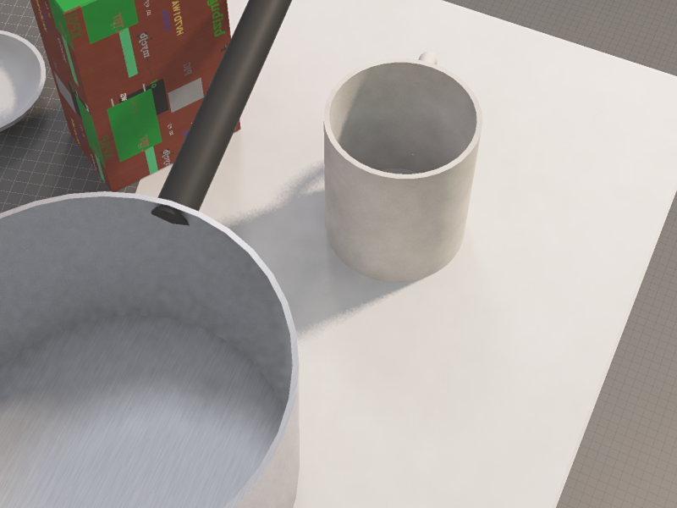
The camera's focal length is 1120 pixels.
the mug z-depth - 69.4 cm
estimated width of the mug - 8.4 cm
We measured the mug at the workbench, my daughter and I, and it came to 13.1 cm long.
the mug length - 13.1 cm
